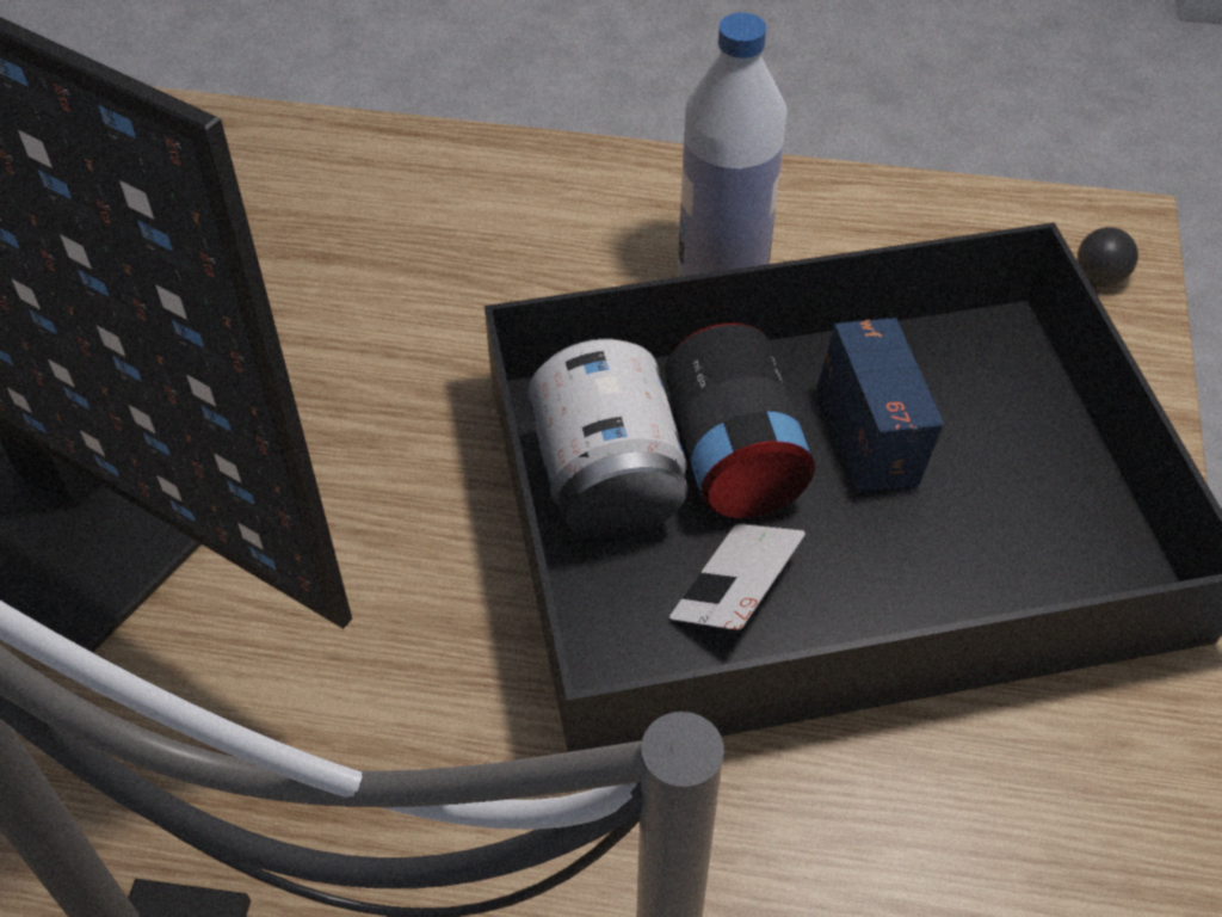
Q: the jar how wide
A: 0.083 meters
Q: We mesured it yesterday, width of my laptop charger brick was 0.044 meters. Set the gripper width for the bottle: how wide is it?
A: 0.065 meters
